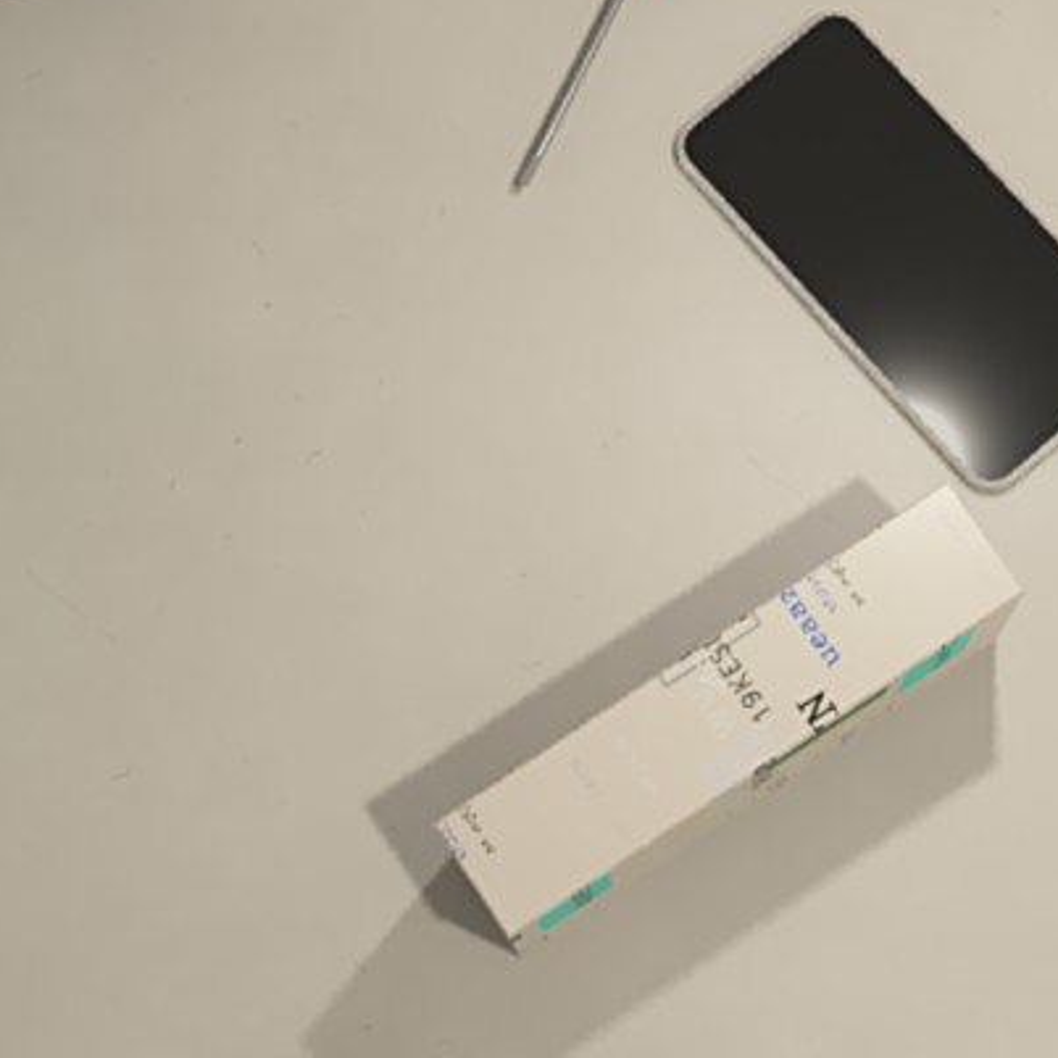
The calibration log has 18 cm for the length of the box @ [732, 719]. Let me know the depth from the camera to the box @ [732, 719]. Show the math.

Actual span = 18.0 cm (your figure)
Opposite edges: (477, 891), (993, 546)
Span in the image = √((993 - 477)² + (891 - 546)²) = 621 px
Focal length ≈ 3430 px
Depth = focal length · actual span / span in the image = 3430 · 18.0 / 621 = 99.4 cm
